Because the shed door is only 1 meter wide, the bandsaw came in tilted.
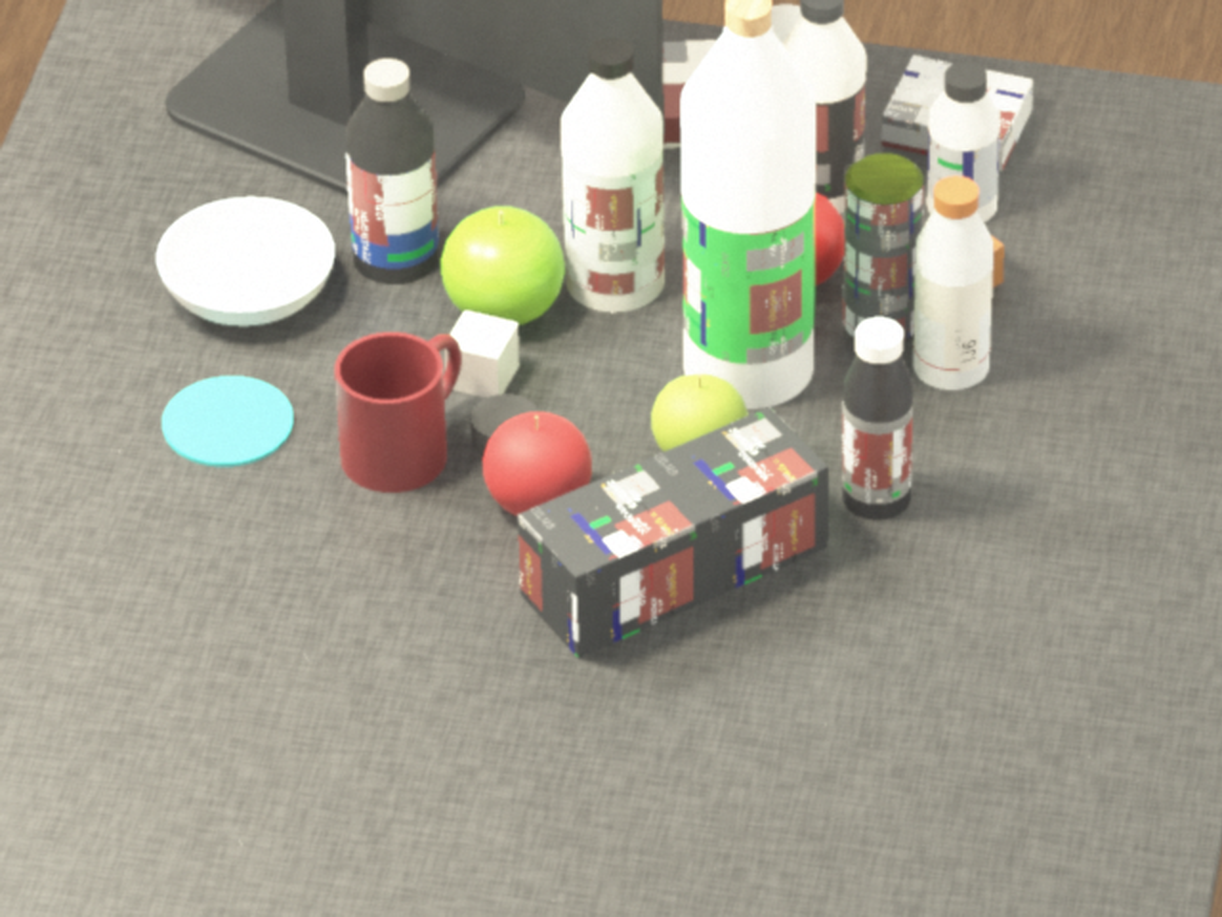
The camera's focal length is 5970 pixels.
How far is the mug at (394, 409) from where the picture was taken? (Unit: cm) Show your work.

Actual span ≈ 10.6 cm
Opposite edges: (398, 333), (398, 491)
Apparent span = 491 - 333 = 158 px
Distance = focal length · actual span / apparent span = 5970 · 10.6 / 158 = 400.5 cm
